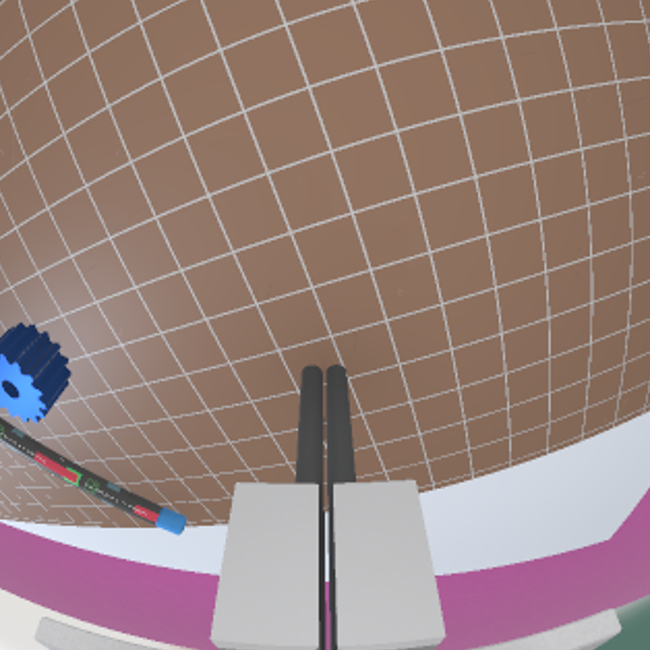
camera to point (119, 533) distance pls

That's 20.6 cm.

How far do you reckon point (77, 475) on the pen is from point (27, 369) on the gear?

Approximately 7.3 cm.

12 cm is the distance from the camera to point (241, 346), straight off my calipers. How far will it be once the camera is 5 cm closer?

That comes to 7 cm.

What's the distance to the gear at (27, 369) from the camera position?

Depth: 10.8 cm.

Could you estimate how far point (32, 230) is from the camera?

That's 10.1 cm.

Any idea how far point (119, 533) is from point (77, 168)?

Straight line: 19.4 cm.

